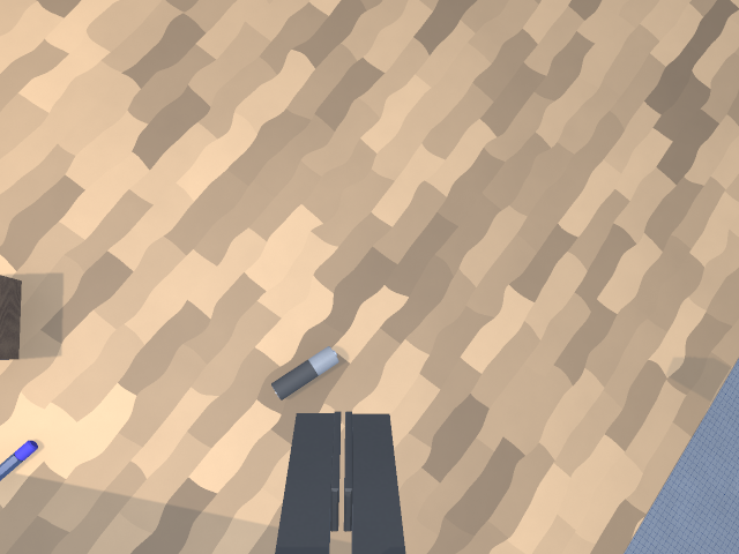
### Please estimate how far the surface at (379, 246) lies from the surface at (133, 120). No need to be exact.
0.21 meters

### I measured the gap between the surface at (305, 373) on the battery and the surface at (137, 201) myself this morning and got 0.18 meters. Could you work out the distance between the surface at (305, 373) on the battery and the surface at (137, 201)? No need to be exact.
0.18 meters

